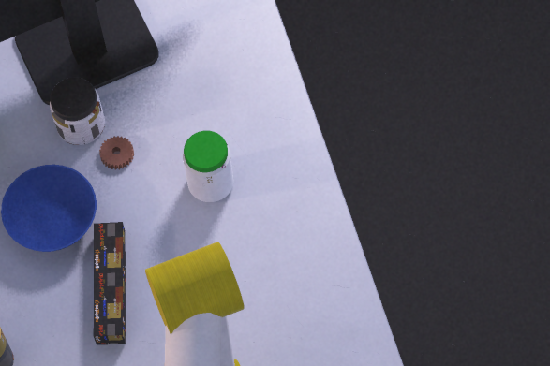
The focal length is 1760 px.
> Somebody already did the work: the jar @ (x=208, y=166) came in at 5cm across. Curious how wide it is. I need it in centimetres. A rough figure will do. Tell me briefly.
5cm
